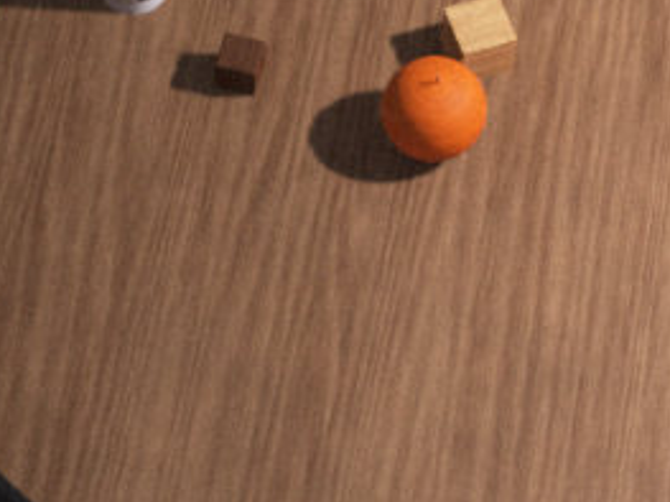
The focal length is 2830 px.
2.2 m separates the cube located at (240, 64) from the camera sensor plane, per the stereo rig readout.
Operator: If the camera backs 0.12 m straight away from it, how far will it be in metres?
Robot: 2.32
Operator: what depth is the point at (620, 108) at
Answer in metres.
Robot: 2.23
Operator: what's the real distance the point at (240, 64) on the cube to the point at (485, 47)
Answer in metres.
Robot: 0.19
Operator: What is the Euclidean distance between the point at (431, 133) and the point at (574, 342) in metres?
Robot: 0.19
